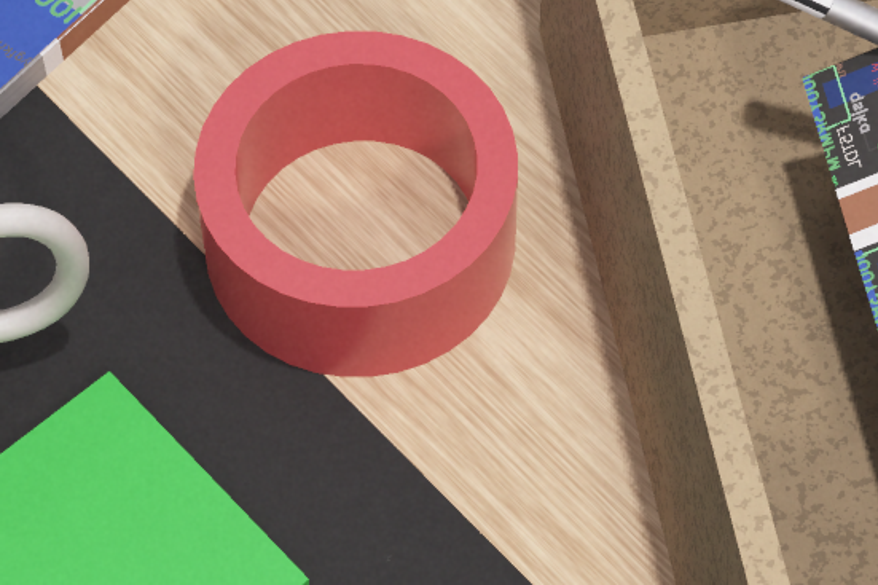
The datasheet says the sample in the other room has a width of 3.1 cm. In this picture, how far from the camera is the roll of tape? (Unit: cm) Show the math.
Actual size ≈ 9.9 cm
Endpoints: (198, 204), (515, 204)
Size in the image = 515 - 198 = 317 px
Focal length ≈ 2810 px
Depth = focal length × actual size / size in the image = 2810 × 9.9 / 317 = 87.8 cm
